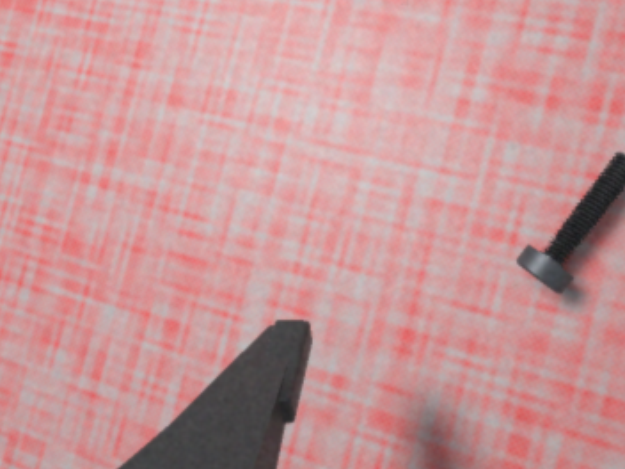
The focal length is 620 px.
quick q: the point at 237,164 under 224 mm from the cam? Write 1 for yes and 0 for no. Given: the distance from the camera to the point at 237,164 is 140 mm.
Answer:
1
